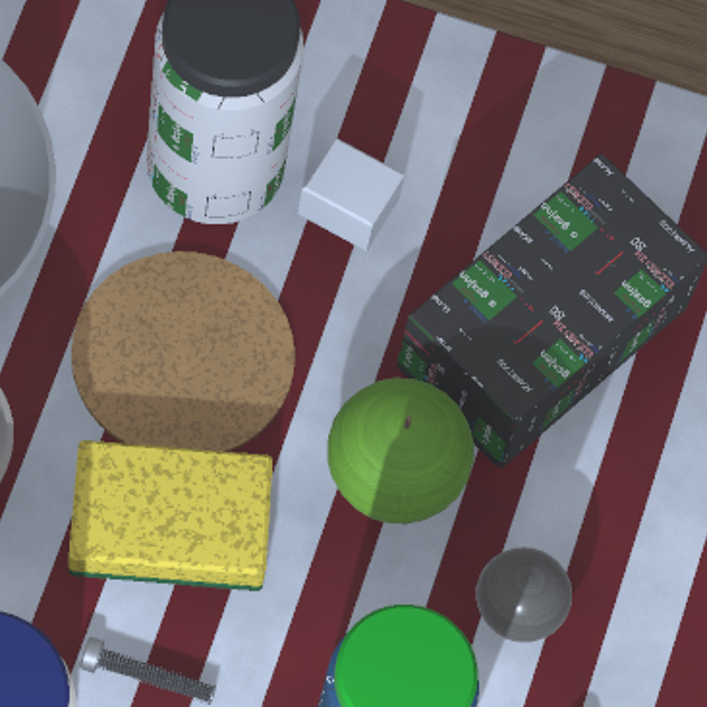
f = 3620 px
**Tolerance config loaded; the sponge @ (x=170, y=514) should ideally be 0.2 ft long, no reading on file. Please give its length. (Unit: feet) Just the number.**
0.3

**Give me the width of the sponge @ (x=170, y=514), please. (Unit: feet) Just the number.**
0.2

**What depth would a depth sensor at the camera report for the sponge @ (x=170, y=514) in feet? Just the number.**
5.4

